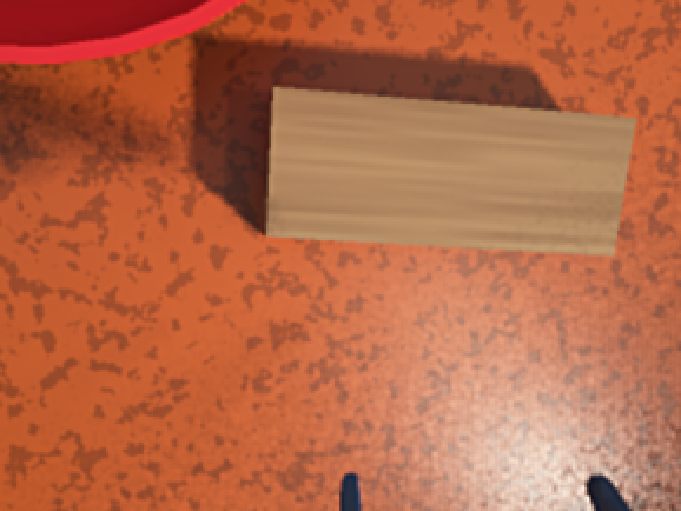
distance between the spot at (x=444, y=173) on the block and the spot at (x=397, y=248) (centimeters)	3.4
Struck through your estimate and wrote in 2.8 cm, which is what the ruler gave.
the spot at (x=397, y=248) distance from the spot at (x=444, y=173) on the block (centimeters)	2.8
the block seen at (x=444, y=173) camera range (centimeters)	13.3
